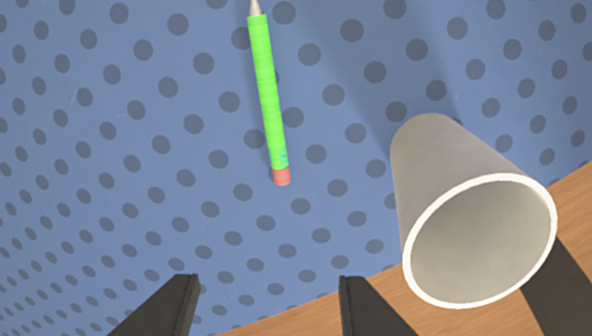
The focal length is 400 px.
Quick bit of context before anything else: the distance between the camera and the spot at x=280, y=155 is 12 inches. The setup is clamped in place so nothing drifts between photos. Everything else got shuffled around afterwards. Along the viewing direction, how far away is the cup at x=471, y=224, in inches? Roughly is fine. 10 inches
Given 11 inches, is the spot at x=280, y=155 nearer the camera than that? no
